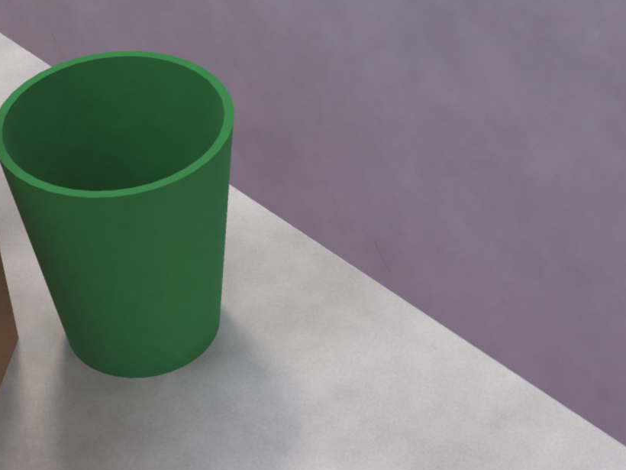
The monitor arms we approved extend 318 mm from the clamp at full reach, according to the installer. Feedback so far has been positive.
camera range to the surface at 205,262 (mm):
548
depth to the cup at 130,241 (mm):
522
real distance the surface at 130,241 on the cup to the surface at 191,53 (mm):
562
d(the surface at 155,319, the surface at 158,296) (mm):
11
